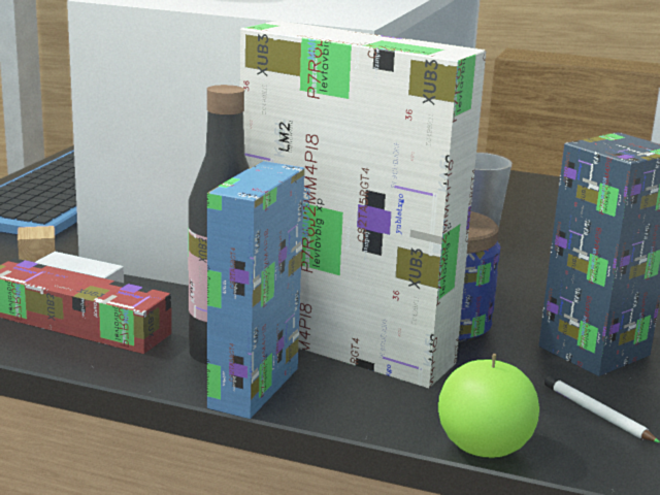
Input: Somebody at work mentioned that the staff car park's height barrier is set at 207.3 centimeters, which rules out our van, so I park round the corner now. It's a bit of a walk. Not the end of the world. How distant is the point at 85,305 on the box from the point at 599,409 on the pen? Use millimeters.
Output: About 440 mm
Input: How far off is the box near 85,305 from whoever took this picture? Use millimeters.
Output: About 917 mm
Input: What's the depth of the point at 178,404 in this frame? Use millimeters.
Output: About 833 mm
